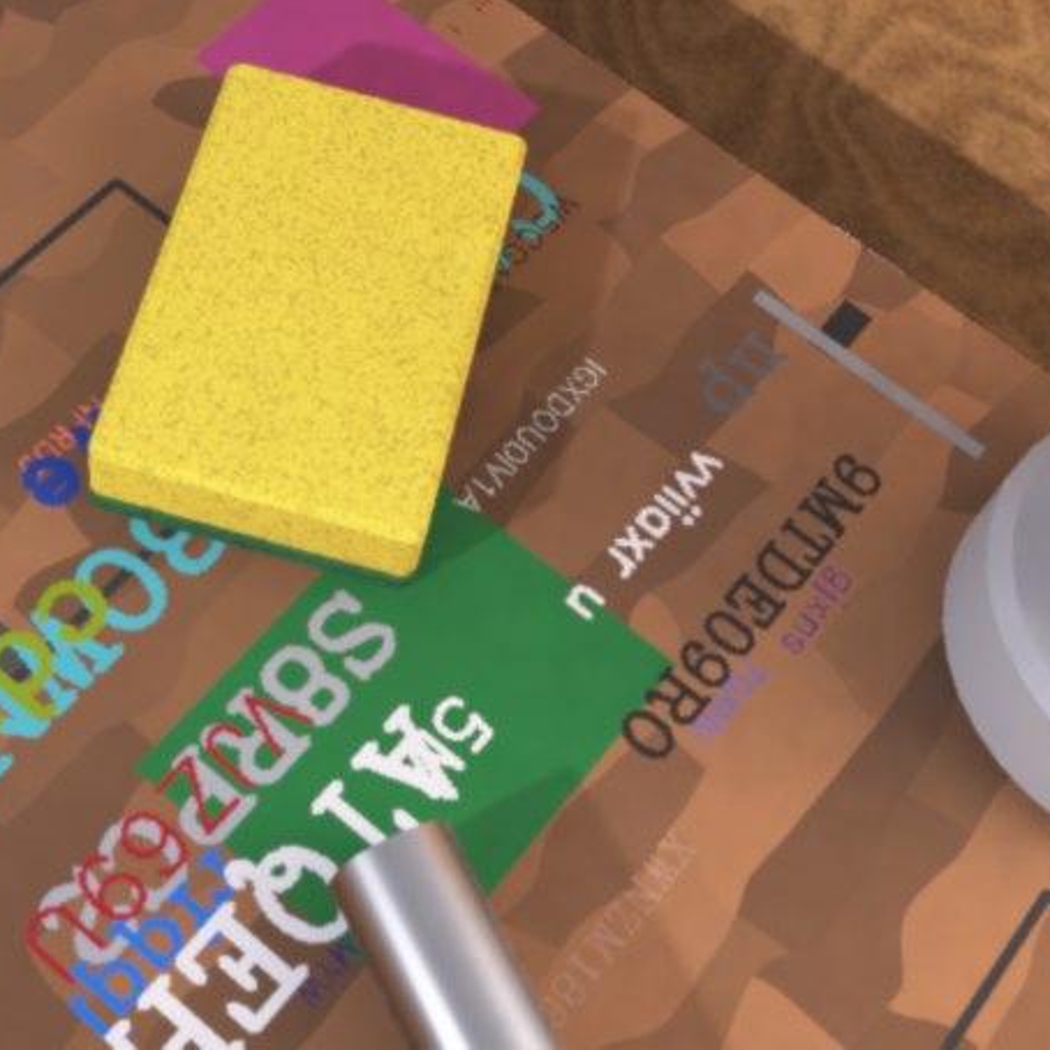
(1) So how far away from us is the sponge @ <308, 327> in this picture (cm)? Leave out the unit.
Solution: 45.5
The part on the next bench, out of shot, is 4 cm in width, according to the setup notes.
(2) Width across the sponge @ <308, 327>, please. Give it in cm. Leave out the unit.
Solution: 7.2
